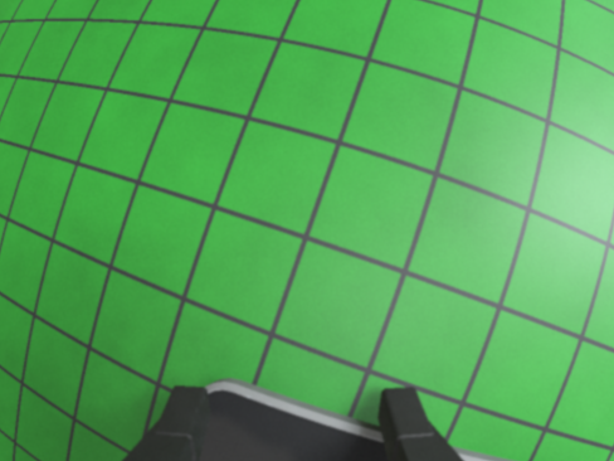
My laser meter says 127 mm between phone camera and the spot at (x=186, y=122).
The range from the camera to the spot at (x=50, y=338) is 126 mm.
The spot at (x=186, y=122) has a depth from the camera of 127 mm.
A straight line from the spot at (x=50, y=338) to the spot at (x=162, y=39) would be 114 mm long.
